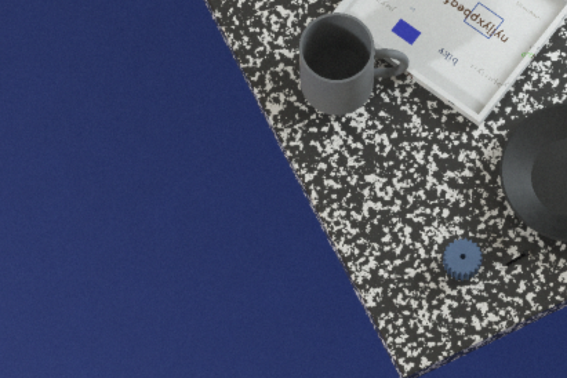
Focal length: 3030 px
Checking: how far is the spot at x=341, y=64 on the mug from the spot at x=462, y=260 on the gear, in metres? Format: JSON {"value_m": 0.26}
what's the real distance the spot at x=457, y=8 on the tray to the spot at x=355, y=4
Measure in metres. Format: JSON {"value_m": 0.11}
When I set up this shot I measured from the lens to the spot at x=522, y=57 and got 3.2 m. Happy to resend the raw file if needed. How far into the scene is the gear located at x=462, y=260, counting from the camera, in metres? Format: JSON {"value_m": 3.11}
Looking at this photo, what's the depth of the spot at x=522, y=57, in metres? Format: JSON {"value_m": 3.2}
